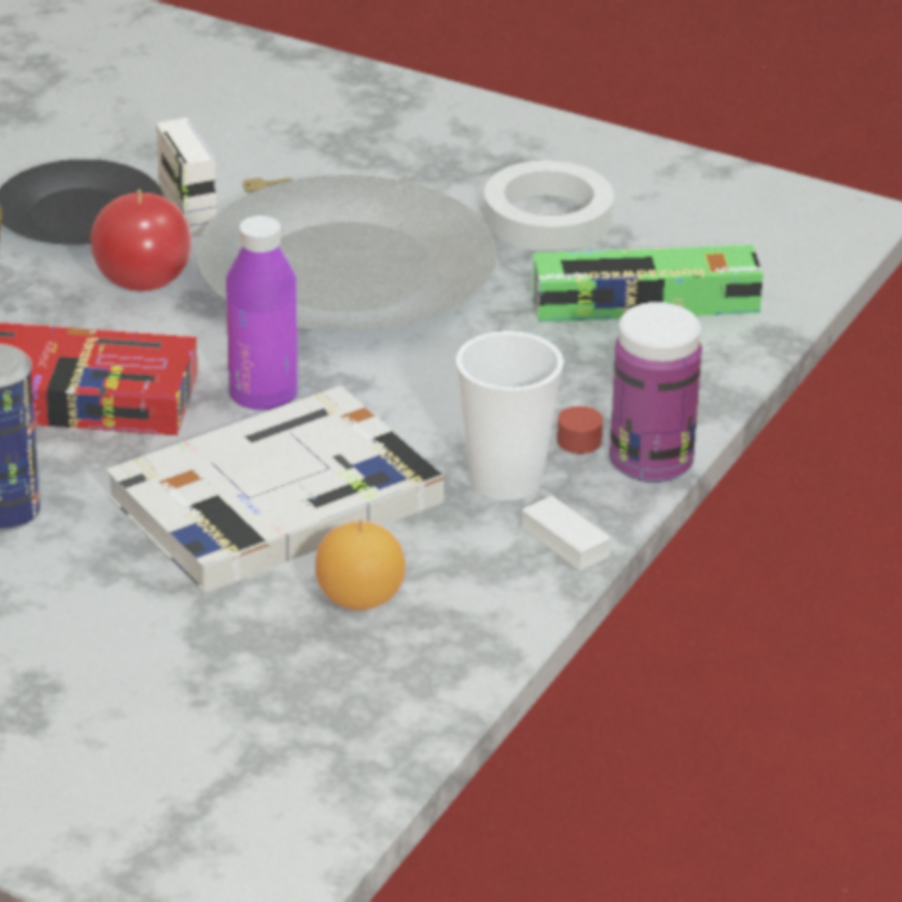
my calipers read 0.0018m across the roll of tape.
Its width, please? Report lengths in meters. Roughly 0.1m. The 0.0018m figure must have the wrong number or unit.
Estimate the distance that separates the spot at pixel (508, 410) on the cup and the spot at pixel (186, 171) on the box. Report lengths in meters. 0.46m
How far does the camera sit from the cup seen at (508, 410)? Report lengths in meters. 2.37m
